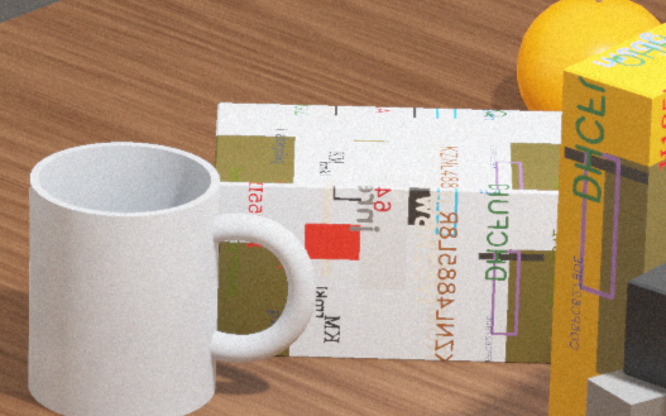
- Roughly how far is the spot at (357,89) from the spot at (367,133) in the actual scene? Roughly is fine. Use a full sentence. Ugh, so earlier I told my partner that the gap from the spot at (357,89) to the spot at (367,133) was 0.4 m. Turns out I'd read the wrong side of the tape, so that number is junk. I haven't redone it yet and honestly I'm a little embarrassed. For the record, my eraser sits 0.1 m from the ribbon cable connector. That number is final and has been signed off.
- The segment joining the spot at (357,89) and the spot at (367,133) has a length of 0.2 m.
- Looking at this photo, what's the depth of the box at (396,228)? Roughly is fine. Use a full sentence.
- Seen from the camera, the box at (396,228) lies at a depth of 2.5 m.
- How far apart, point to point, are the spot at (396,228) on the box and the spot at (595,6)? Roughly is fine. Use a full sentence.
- A straight line from the spot at (396,228) on the box to the spot at (595,6) would be 0.2 m long.
